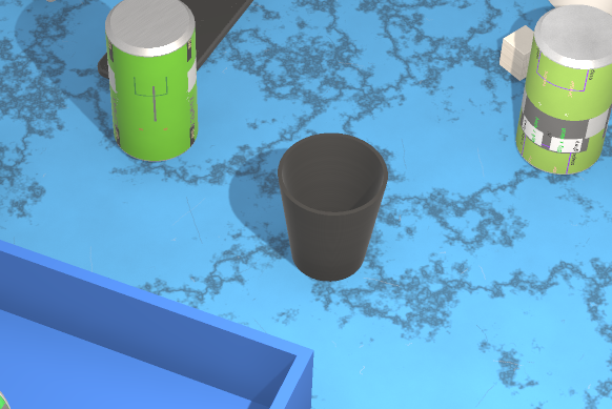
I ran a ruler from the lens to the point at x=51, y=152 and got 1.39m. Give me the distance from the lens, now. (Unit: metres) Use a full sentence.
Along the camera's viewing axis, the point at x=51, y=152 is 1.39m out.
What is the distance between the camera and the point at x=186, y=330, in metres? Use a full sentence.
The range from the camera to the point at x=186, y=330 is 1.21m.
